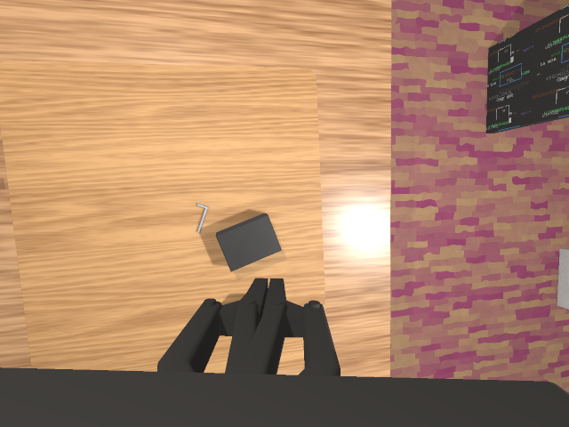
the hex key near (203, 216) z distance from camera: 417 millimetres
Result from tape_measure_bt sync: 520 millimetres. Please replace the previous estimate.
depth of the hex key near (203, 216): 520 millimetres
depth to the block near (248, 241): 501 millimetres
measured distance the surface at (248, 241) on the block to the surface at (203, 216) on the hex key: 93 millimetres
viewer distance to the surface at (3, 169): 463 millimetres
